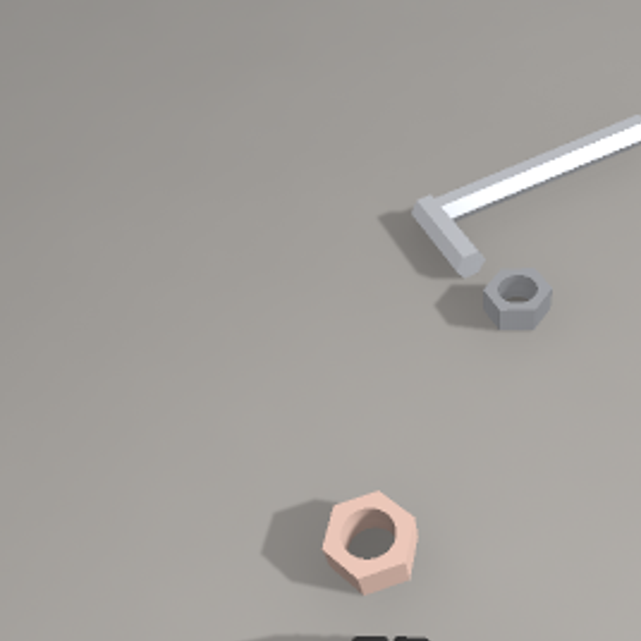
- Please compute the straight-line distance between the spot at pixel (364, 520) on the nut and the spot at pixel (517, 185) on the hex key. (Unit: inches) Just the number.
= 4.9
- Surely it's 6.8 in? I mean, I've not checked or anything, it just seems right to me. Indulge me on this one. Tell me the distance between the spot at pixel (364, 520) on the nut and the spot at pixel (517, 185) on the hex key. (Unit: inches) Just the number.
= 4.9
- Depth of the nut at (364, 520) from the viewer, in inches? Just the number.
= 6.3
